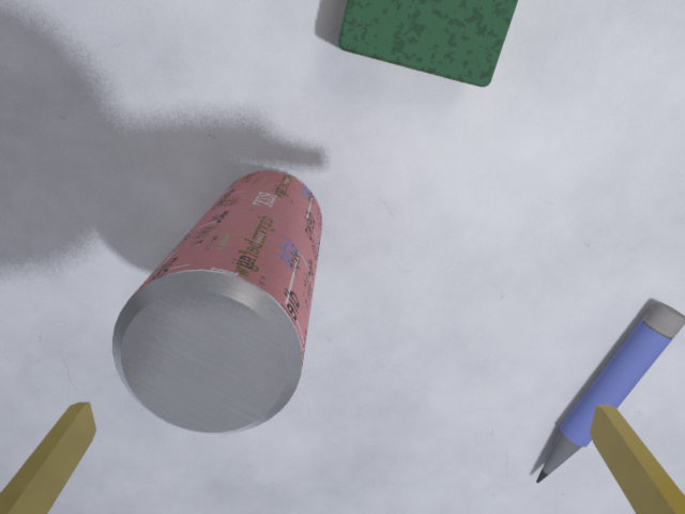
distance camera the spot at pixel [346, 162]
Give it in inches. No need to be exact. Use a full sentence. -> Measured from the camera, the spot at pixel [346, 162] is 10 inches away.
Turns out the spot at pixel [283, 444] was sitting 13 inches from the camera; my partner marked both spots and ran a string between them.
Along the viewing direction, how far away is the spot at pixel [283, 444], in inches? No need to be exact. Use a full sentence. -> The spot at pixel [283, 444] has a depth from the camera of 13 inches.
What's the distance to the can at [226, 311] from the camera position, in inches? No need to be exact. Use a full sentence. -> The camera depth at the can at [226, 311] is 5 inches.
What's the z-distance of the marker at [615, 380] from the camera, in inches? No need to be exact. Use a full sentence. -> The camera depth at the marker at [615, 380] is 12 inches.
